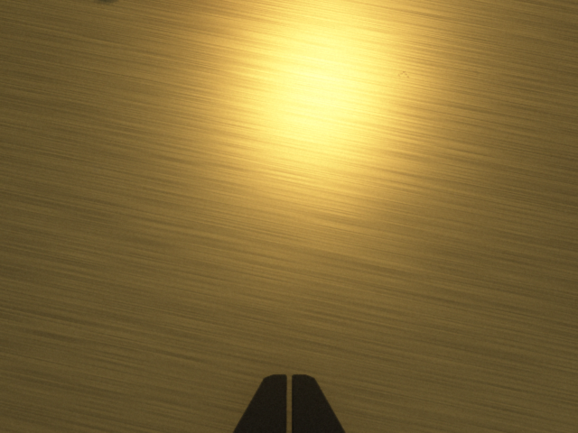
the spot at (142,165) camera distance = 0.147 meters
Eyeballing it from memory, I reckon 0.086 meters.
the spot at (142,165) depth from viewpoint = 0.147 meters
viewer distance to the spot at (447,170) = 0.149 meters
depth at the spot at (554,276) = 0.14 meters
